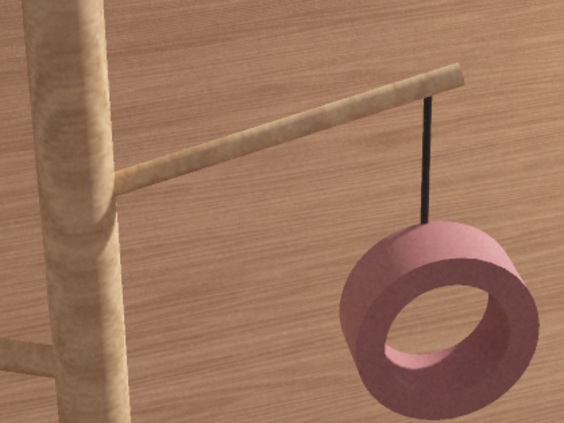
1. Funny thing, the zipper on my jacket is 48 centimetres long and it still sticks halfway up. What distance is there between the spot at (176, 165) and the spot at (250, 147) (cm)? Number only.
1.8
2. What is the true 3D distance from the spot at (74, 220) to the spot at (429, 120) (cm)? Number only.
8.8
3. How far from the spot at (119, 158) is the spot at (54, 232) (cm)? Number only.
64.1
